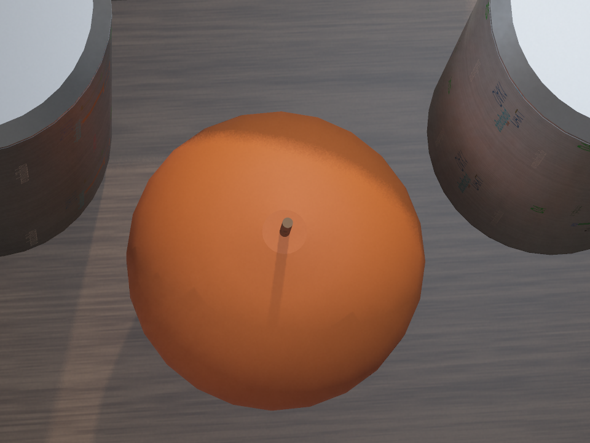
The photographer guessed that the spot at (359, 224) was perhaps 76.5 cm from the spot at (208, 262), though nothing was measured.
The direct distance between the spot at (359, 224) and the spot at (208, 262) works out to 3.7 cm.
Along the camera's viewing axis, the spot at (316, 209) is 59.4 cm out.
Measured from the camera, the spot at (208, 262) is 59.3 cm away.
